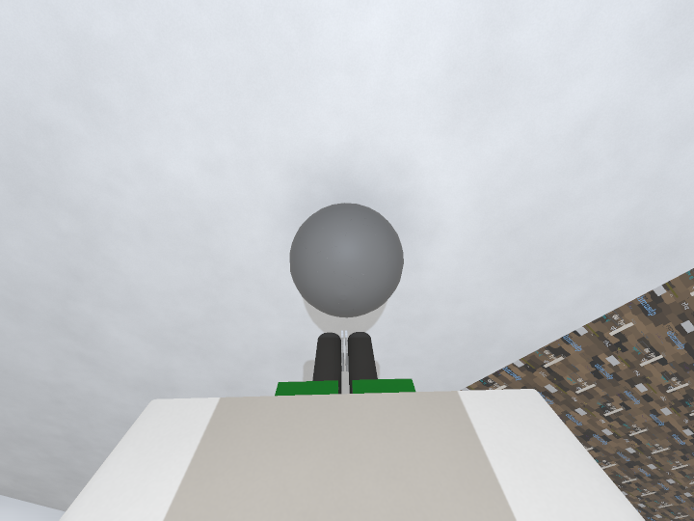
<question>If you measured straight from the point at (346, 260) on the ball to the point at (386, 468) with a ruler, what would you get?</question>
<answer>~93 mm.</answer>
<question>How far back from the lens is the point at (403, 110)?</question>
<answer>~162 mm.</answer>
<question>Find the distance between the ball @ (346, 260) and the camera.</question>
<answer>~144 mm.</answer>
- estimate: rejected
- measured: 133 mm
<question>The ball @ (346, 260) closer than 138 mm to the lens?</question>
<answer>Yep.</answer>
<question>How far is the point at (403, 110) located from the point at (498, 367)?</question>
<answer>~222 mm.</answer>
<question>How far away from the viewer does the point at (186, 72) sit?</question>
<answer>~145 mm.</answer>
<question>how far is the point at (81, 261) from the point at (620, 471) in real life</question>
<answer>~2622 mm.</answer>
